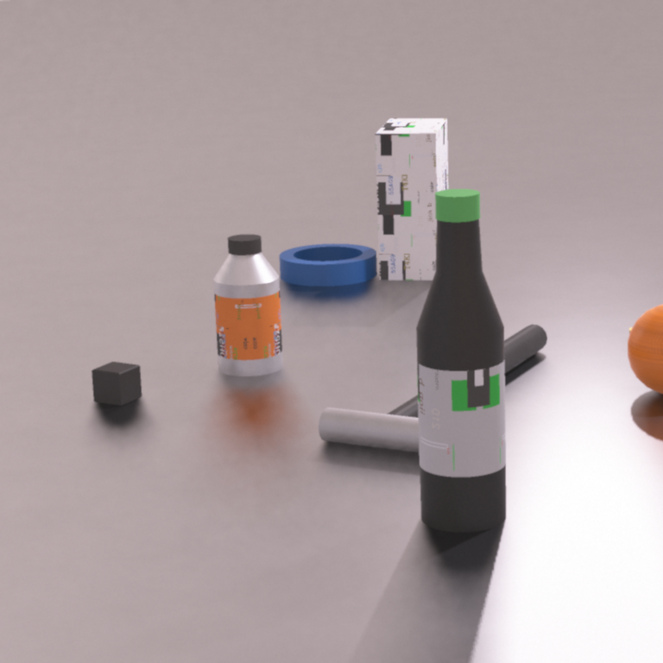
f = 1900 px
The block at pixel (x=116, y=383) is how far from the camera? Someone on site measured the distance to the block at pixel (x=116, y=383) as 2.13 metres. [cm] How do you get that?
Depth ≈ 213.0 cm (given)
No estimate is needed, so the answer is 213.0 cm.
